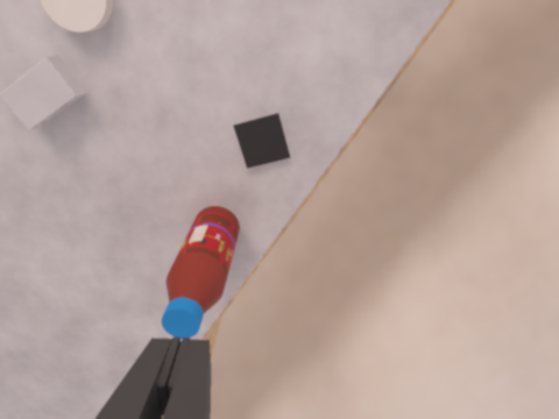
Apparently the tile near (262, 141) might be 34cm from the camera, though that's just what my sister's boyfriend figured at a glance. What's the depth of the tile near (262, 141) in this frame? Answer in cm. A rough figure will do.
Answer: 38
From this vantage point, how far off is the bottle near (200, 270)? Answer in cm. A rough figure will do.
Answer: 32
